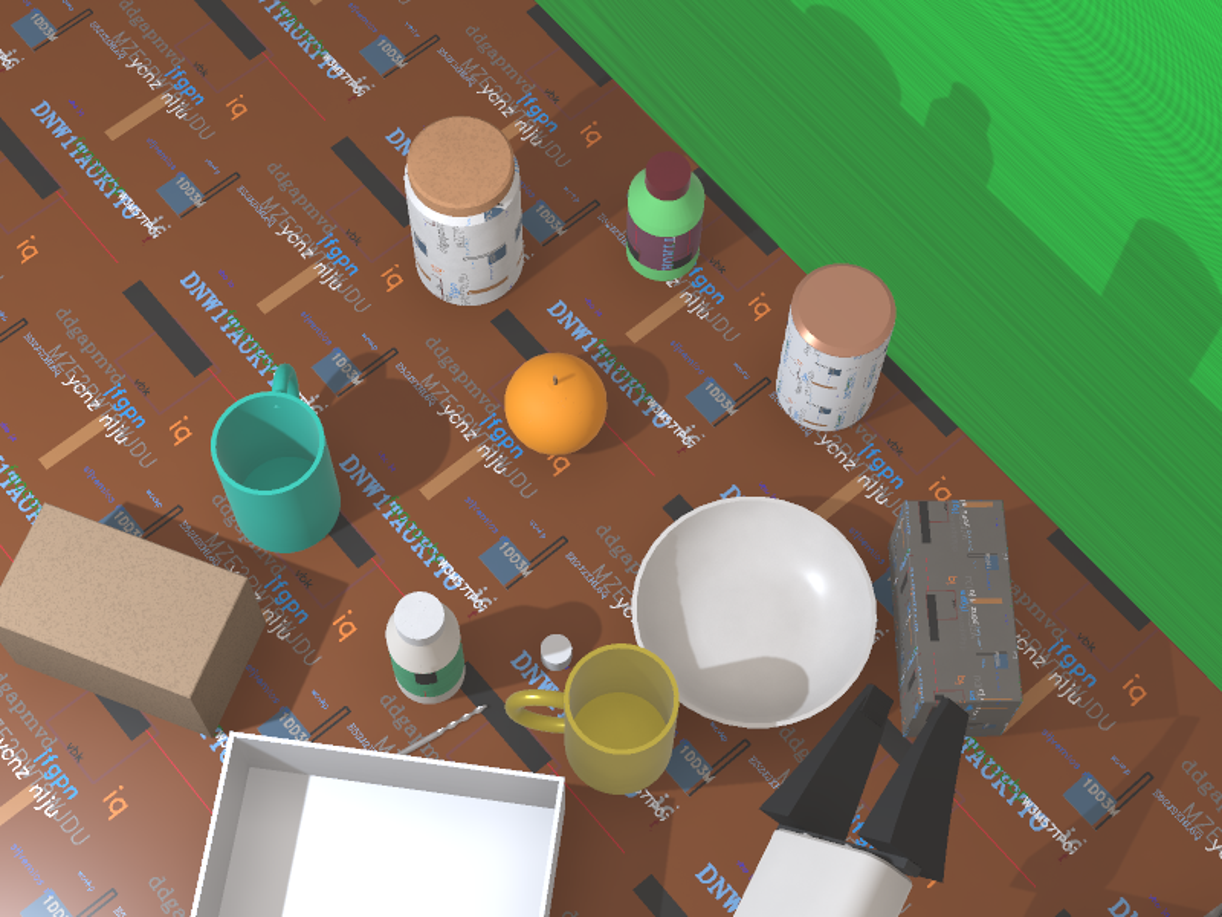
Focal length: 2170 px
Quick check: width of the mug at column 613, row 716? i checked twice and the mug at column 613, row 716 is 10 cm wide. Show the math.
Actual size ≈ 10.0 cm (from the question)
There's nothing to calculate: the width is 10.0 cm.
